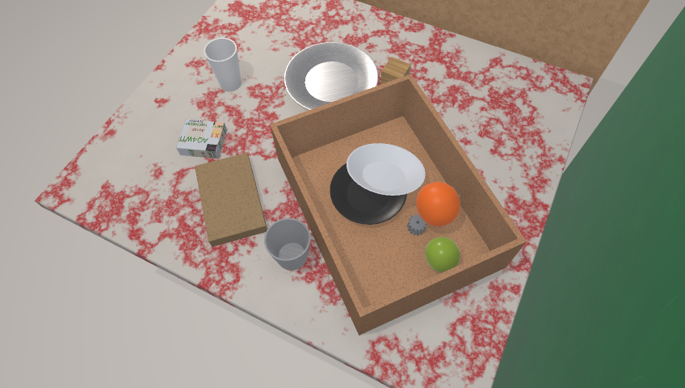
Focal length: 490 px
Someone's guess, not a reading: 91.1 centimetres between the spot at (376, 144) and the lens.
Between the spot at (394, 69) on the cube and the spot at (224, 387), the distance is 110.9 centimetres.
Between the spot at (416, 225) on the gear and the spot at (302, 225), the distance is 21.6 centimetres.
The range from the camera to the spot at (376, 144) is 98.8 centimetres.
